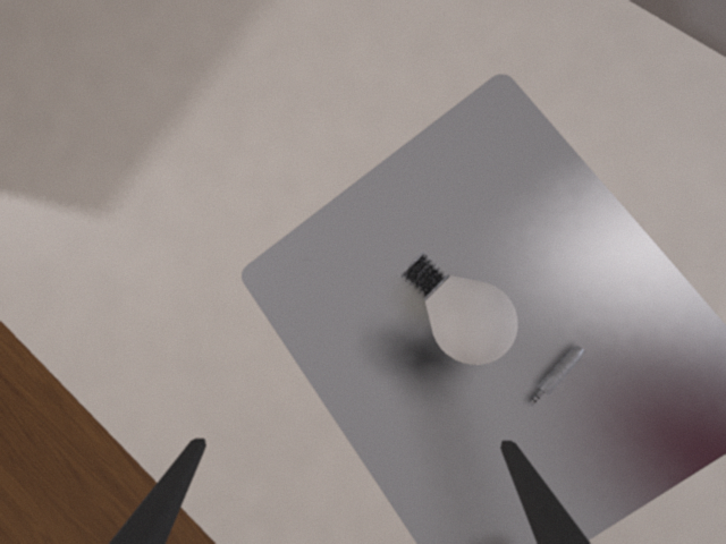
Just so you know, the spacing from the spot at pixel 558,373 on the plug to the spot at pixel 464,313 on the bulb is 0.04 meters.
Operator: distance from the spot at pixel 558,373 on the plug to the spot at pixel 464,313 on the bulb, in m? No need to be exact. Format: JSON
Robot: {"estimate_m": 0.04}
